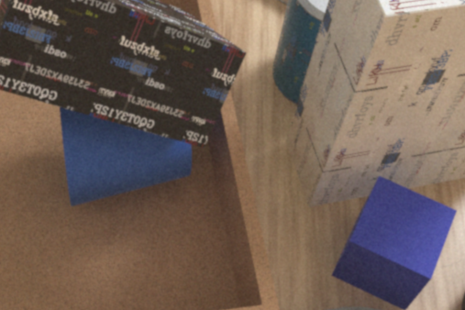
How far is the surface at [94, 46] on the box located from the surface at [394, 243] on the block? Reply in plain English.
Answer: Going straight from the surface at [94, 46] on the box to the surface at [394, 243] on the block covers 23.6 centimetres.
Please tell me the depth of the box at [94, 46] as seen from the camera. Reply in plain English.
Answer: The box at [94, 46] is at a depth of 45.3 centimetres.
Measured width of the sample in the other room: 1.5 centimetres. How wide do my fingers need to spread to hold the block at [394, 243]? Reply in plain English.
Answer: The width of the block at [394, 243] is 5.9 centimetres.
